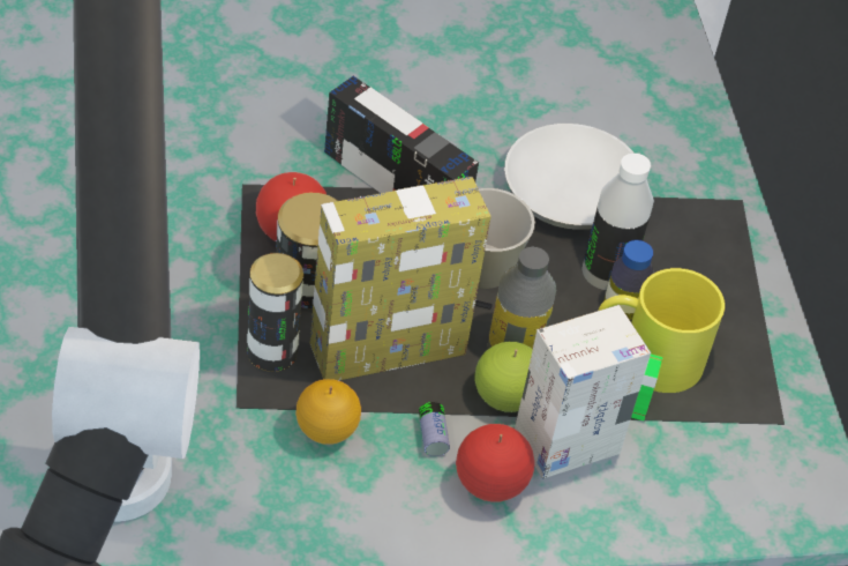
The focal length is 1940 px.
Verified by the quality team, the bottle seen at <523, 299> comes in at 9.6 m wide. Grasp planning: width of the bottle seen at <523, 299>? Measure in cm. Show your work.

9.6 m can't be right, so I'll go by the picture.
Distance from the camera ≈ 197.0 cm
Edges: (498, 294), (551, 305)
Span in pixels = sqrt((551 - 498)^2 + (305 - 294)^2) = 54 px
Physical span = distance from the camera * span in pixels / focal length = 197.0 * 54 / 1940 = 5.5 cm
